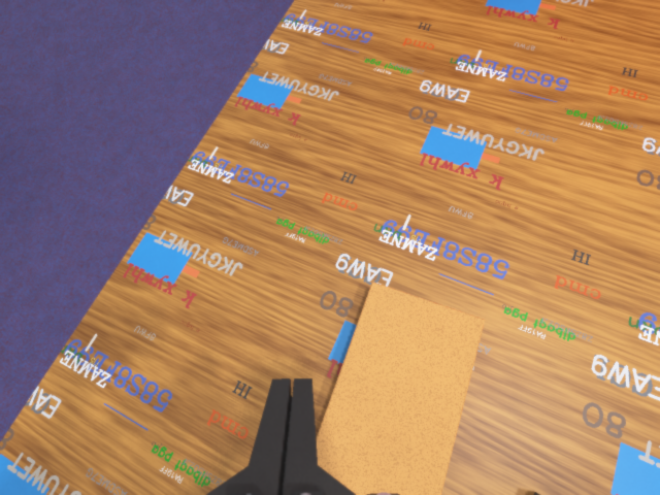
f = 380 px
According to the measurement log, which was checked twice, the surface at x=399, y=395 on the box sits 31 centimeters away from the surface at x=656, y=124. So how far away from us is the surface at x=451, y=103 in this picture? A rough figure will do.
35 centimeters
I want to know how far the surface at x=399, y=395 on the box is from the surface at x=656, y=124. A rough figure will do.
31 centimeters
